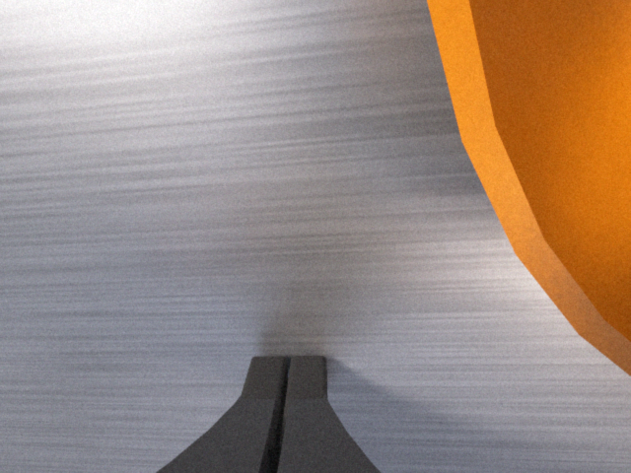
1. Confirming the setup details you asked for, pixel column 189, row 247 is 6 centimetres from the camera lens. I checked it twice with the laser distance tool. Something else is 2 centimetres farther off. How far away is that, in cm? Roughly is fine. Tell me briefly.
That comes to 8 centimetres.
